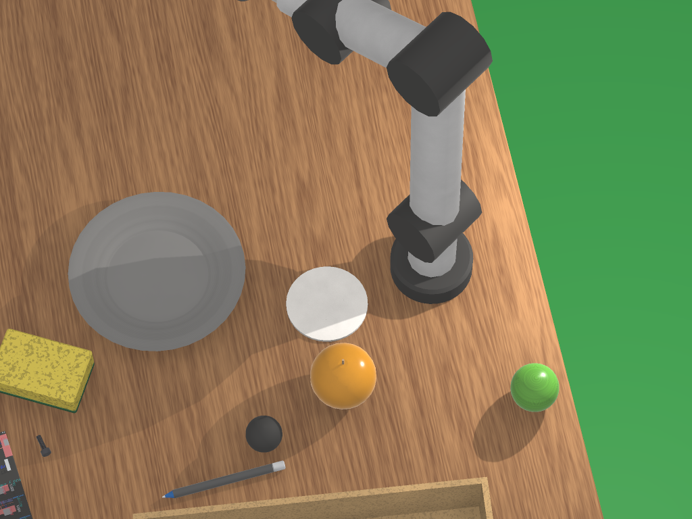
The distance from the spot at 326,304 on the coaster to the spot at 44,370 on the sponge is 0.34 metres.
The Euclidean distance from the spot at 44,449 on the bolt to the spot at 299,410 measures 0.3 metres.
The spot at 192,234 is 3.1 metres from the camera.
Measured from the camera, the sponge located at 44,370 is 2.99 metres away.
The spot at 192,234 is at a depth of 3.1 metres.
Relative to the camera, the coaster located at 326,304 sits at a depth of 3.06 metres.
